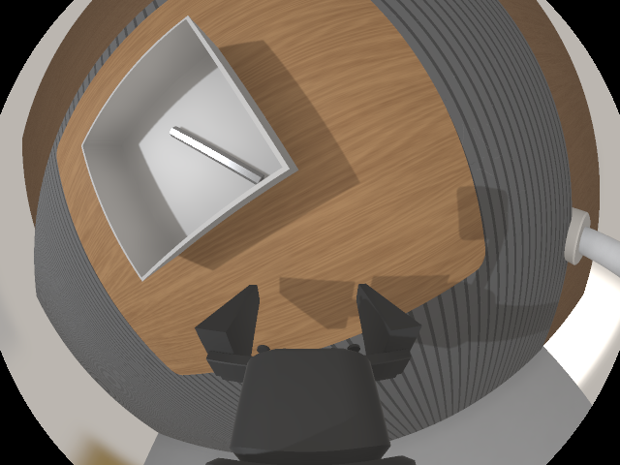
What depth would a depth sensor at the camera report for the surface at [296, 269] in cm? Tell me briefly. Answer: Its depth is about 14.8 cm.
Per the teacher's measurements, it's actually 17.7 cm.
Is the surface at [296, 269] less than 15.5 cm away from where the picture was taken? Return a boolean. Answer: false
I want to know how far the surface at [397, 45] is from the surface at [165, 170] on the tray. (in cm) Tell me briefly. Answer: 23.8 cm
